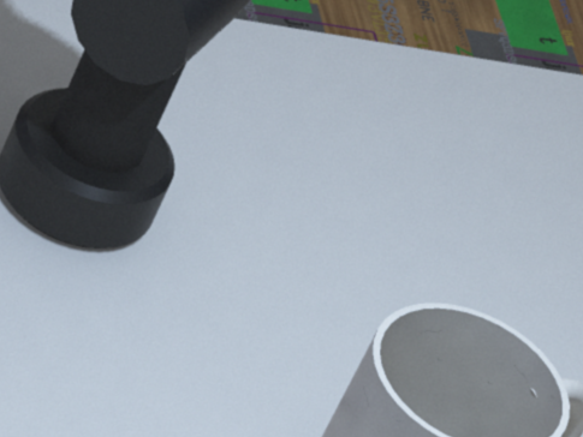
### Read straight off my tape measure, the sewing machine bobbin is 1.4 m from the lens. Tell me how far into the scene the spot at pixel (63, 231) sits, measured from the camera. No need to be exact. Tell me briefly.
Estimated at 1.9 m.

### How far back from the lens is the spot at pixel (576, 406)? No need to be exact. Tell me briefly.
1.8 m.

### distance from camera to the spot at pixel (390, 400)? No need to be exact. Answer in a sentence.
It's roughly 1.7 m from the lens.

